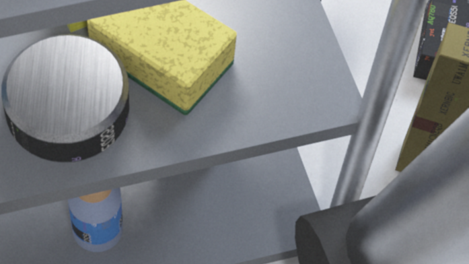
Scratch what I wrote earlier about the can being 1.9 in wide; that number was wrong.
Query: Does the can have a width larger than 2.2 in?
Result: yep
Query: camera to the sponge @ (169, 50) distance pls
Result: 28.9 in
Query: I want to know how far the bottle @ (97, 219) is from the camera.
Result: 33.7 in
